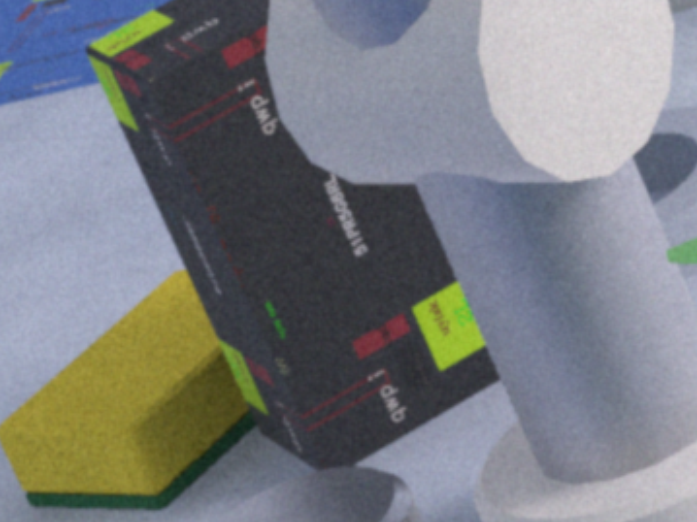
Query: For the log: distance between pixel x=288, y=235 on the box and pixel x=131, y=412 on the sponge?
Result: about 0.11 m
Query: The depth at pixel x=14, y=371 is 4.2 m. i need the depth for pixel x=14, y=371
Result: 4.2 m
